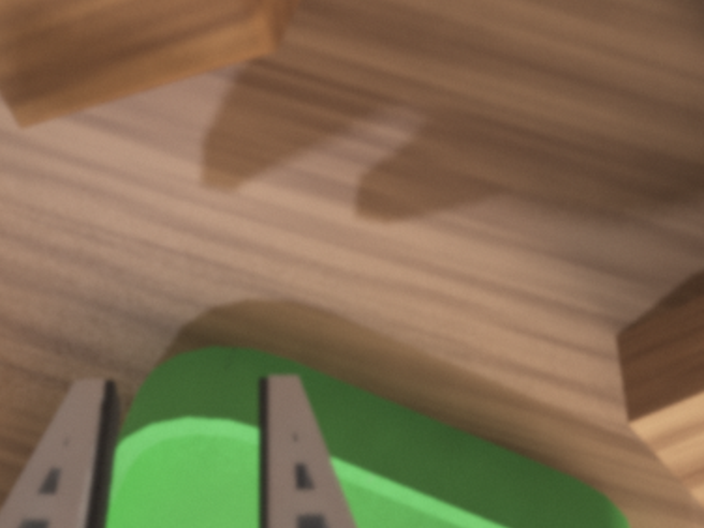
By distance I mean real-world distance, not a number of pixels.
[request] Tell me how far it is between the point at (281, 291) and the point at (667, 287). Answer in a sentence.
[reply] The vector from the point at (281, 291) to the point at (667, 287) has a length of 0.061 m.
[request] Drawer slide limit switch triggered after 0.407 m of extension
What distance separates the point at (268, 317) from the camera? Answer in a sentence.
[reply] Relative to the camera, the point at (268, 317) sits at a depth of 0.165 m.
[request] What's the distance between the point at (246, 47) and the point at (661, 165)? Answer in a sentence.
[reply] As the crow flies, the point at (246, 47) to the point at (661, 165) is 0.064 m.
